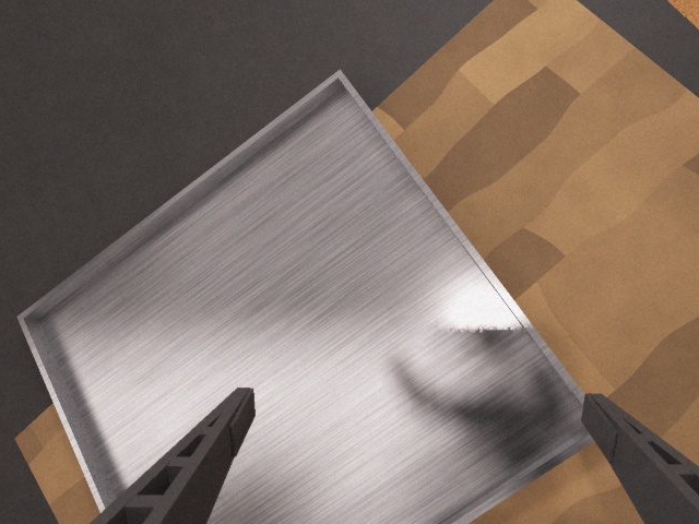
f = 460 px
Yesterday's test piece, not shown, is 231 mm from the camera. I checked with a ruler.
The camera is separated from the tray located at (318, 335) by 246 mm.
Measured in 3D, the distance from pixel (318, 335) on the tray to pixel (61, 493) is 178 mm.
